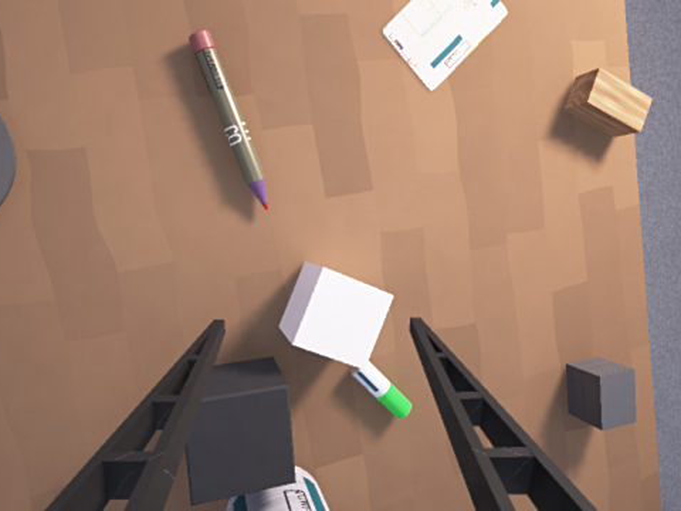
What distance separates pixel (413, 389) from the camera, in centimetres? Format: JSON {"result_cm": 34.1}
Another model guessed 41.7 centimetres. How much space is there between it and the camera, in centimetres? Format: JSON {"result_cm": 34.1}
